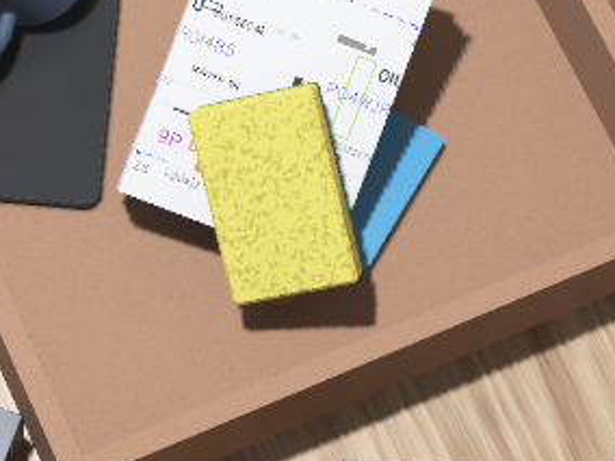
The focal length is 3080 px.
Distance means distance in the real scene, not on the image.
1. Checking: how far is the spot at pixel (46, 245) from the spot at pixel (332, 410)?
They're about 0.2 m apart.
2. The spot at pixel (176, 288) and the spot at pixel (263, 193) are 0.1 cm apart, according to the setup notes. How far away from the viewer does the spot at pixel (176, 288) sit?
It's about 1.8 m away.
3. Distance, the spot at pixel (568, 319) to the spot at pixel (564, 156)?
Roughly 0.1 m in a straight line.
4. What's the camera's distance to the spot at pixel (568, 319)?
Roughly 1.8 m.
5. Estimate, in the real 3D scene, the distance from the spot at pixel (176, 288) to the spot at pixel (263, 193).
I think there's been a mix-up: it looks like 0.1 m, not 0.1 cm.
